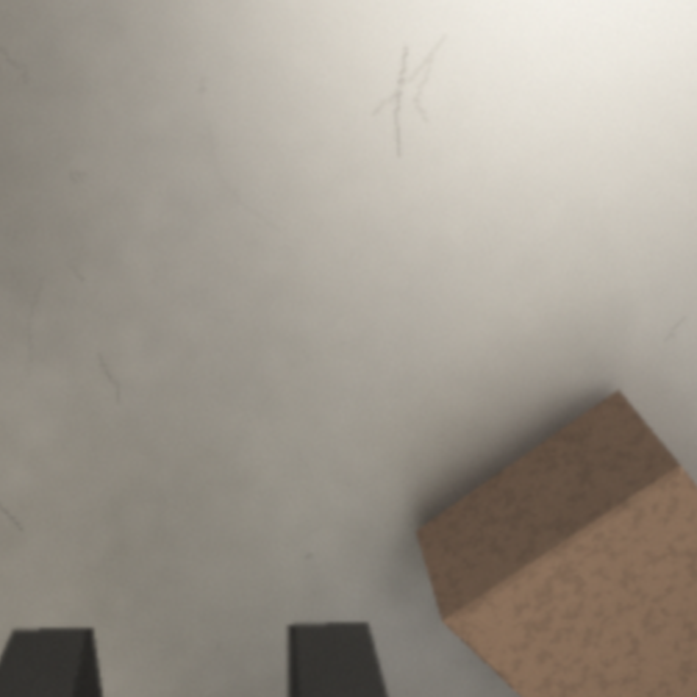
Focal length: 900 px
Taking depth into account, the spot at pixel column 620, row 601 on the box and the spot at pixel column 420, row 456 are 1.7 inches apart.
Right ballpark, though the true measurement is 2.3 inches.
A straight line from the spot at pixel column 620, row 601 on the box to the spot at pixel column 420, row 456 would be 2.3 inches long.
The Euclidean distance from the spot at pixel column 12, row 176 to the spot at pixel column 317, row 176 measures 2.7 inches.
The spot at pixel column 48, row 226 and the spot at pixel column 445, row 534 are 4.9 inches apart.
